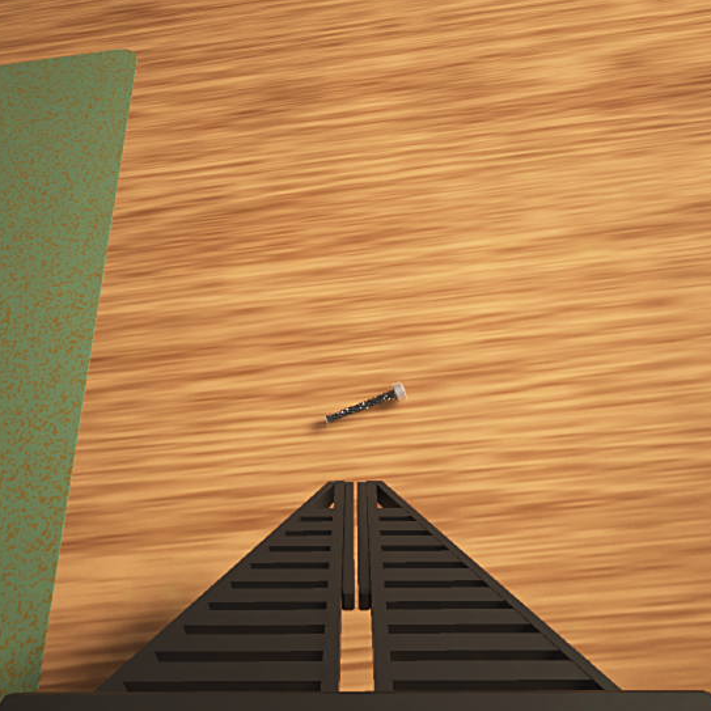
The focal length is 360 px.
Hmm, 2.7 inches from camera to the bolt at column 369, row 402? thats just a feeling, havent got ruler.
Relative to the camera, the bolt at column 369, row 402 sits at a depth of 5.7 inches.
